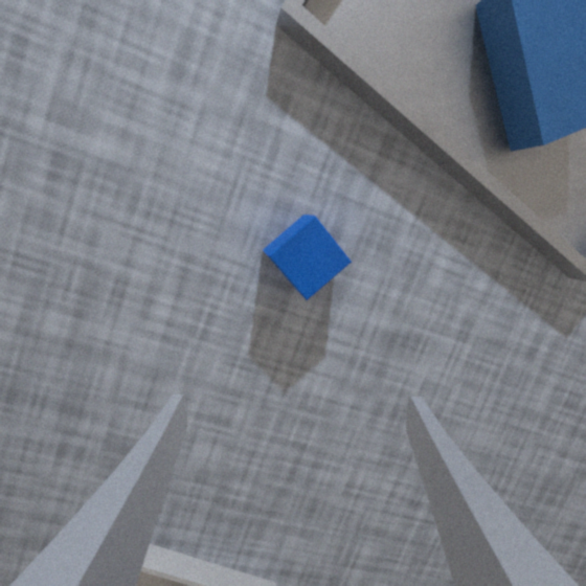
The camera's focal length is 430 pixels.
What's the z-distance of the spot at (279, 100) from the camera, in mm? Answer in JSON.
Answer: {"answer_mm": 229}
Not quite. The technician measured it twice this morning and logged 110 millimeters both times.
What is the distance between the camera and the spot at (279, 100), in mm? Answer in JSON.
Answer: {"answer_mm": 110}
